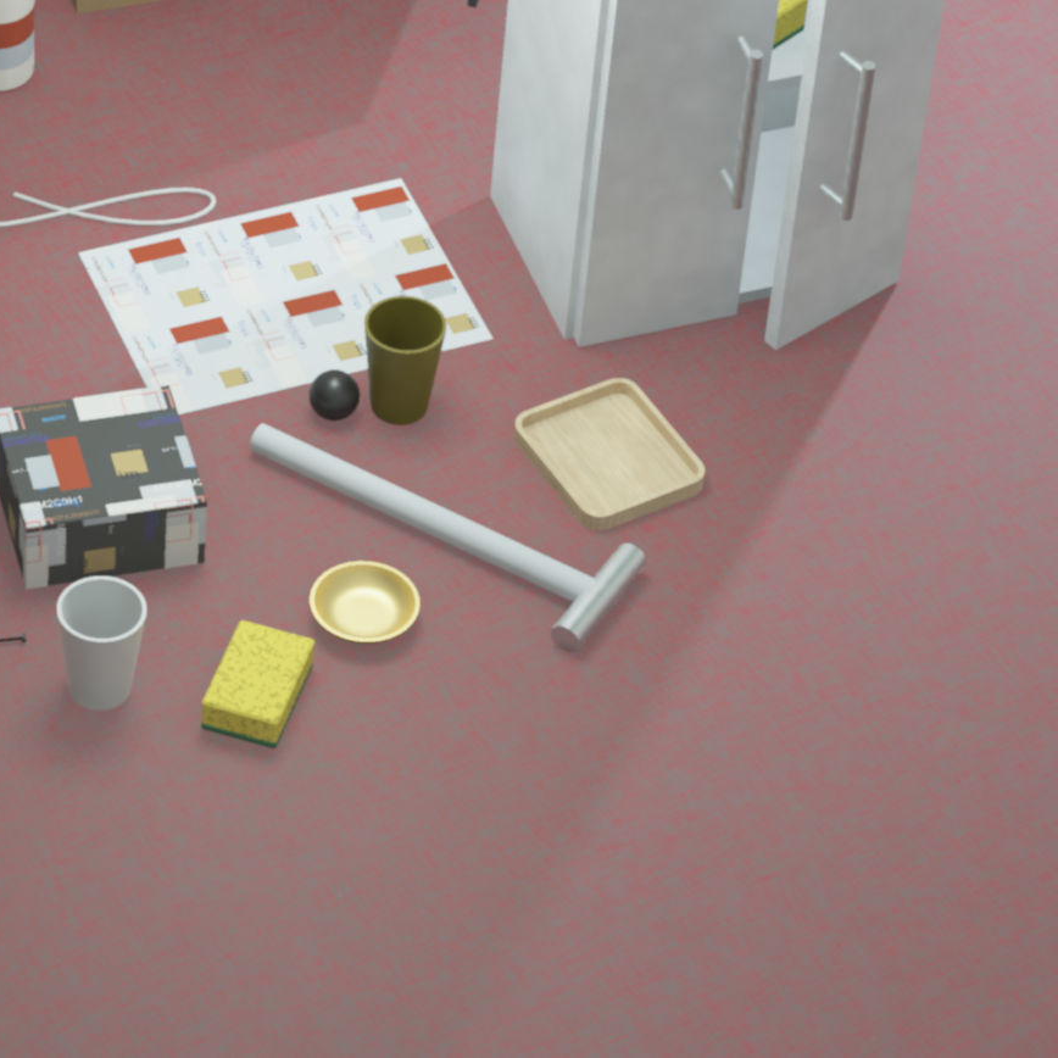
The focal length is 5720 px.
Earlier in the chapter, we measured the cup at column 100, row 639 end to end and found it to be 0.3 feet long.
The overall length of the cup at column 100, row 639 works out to 0.3 feet.
